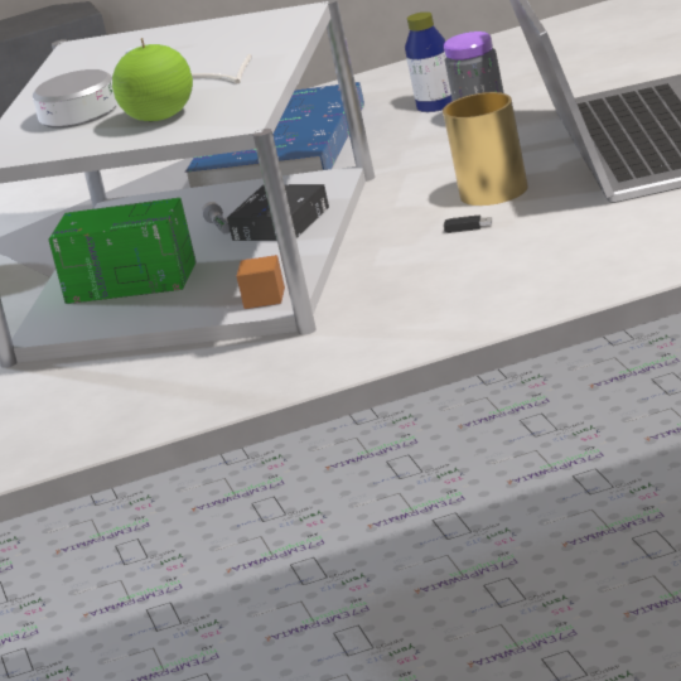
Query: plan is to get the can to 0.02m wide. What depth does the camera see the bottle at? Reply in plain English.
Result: Seen from the camera, the bottle lies at a depth of 2.99m.
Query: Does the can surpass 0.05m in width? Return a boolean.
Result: true
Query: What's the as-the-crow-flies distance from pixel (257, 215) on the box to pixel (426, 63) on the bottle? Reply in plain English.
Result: The vector from pixel (257, 215) on the box to pixel (426, 63) on the bottle has a length of 0.4m.
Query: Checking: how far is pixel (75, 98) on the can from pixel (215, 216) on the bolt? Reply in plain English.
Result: The straight-line distance between pixel (75, 98) on the can and pixel (215, 216) on the bolt is 0.28m.
